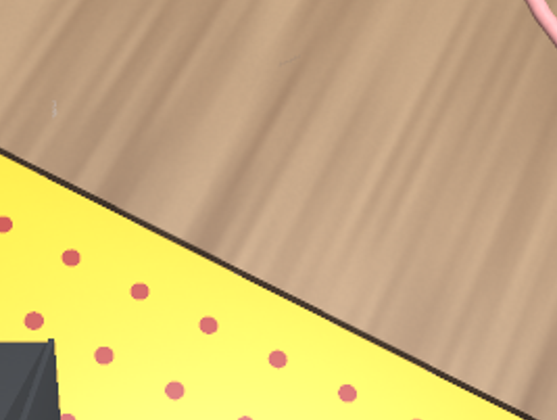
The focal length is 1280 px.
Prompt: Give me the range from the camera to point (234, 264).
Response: 19.8 centimetres

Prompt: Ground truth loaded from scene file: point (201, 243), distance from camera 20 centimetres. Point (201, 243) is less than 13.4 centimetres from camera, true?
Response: no

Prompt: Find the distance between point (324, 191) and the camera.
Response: 20.8 centimetres

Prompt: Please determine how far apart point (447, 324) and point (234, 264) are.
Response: 3.5 centimetres

